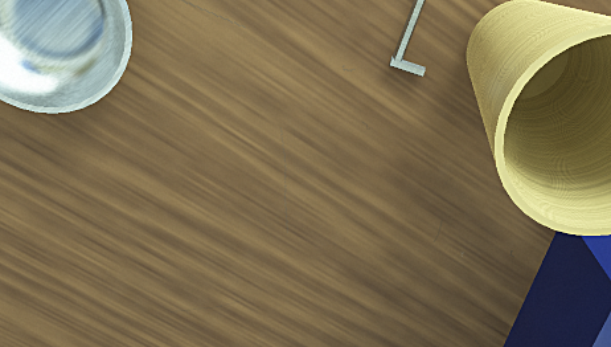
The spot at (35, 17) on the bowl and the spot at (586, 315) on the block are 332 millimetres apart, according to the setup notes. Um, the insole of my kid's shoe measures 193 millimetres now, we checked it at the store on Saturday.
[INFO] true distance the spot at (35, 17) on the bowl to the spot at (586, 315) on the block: 332 millimetres
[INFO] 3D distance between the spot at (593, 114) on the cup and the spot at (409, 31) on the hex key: 102 millimetres
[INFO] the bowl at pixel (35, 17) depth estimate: 335 millimetres
